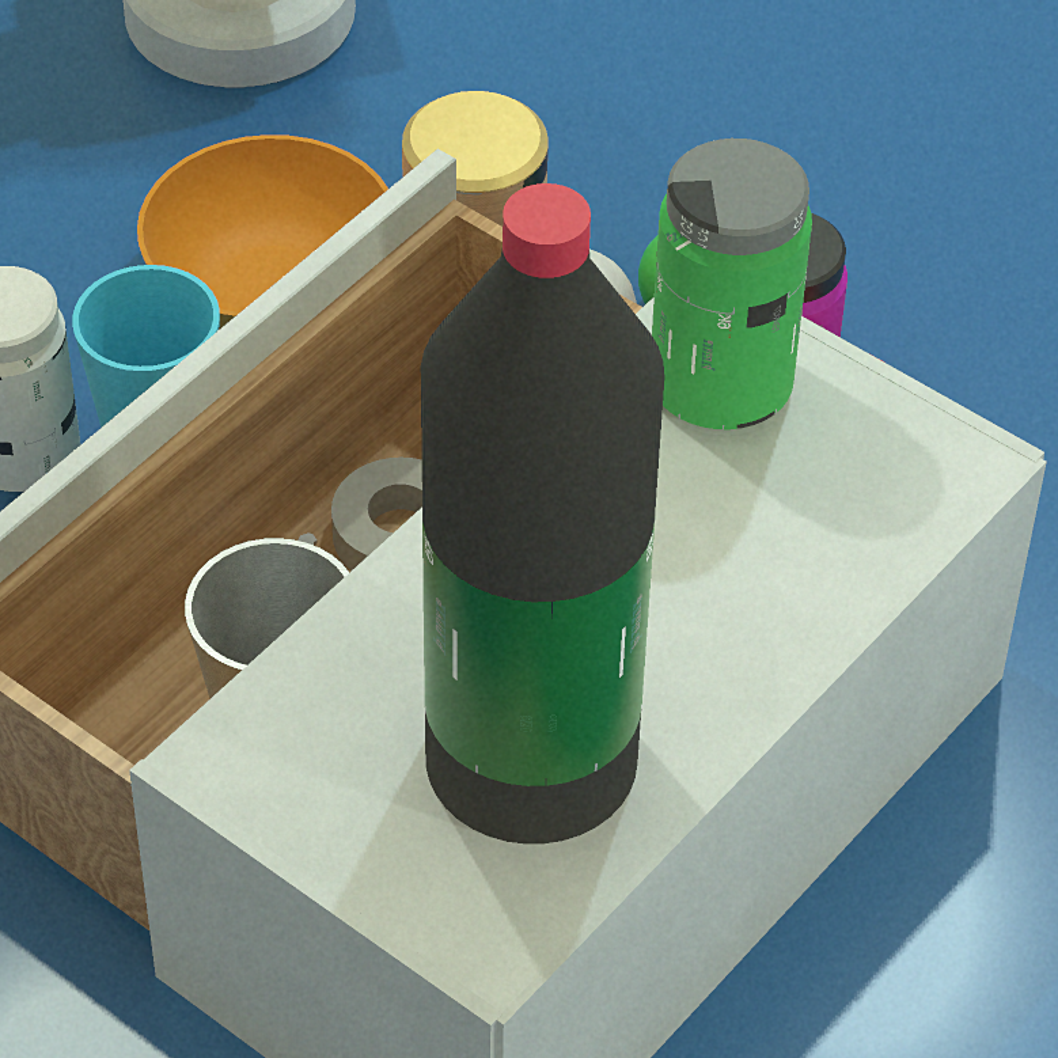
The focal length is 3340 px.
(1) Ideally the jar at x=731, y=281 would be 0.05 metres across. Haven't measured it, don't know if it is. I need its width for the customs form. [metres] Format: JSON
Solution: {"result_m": 0.06}
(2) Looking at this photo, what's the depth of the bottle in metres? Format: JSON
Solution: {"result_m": 1.21}
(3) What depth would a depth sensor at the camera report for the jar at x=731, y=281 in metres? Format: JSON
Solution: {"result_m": 1.42}
